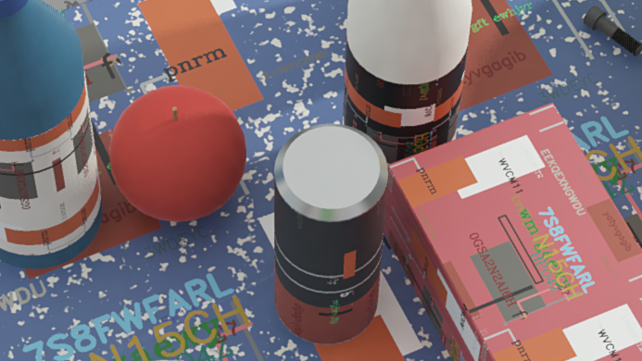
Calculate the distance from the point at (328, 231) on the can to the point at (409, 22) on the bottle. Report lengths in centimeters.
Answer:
10.7 centimetres or so.
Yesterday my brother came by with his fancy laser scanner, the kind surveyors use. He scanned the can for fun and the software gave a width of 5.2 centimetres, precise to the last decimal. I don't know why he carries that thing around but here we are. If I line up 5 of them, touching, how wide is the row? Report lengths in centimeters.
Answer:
That would be 26 centimetres.
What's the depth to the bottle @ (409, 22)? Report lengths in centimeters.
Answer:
It's 102.3 centimetres away.
